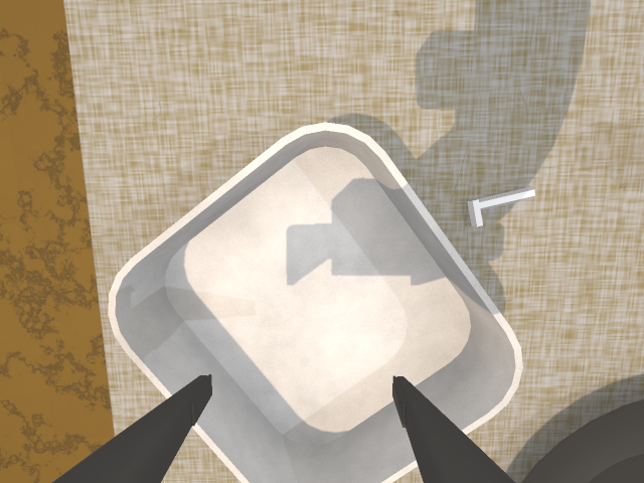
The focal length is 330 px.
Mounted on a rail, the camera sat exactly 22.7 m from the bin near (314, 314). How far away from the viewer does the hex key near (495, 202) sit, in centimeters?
~21.1 centimeters.
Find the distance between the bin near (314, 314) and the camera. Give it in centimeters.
About 22.7 centimeters, going by the photo. Is 22.7 m a typo?
